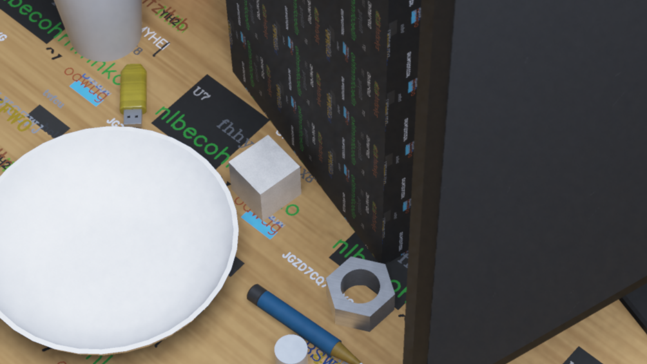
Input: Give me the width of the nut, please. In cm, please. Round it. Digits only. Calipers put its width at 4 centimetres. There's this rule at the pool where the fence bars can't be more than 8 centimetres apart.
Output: 4
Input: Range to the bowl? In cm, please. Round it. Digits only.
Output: 110
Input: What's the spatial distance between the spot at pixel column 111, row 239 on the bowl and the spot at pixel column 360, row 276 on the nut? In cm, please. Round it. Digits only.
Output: 16
